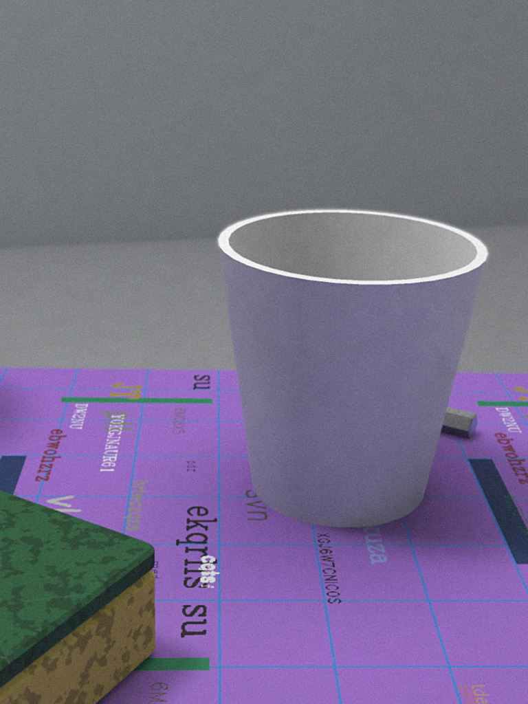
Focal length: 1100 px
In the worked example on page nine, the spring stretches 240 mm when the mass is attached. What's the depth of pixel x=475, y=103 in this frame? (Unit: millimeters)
about 3136 mm
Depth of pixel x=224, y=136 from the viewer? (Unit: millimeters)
about 2982 mm
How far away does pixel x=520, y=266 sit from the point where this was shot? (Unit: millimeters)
about 2912 mm
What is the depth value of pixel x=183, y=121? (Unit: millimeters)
about 2939 mm
